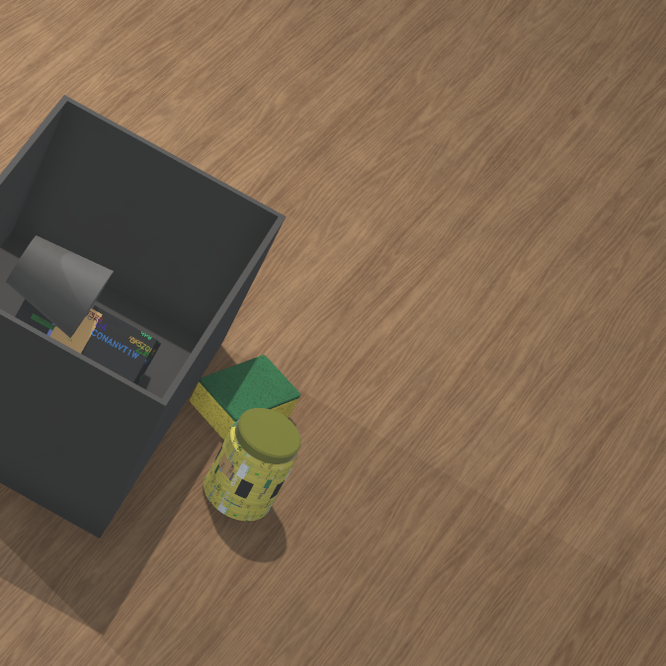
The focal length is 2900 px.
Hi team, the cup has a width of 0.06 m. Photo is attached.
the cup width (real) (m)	0.06
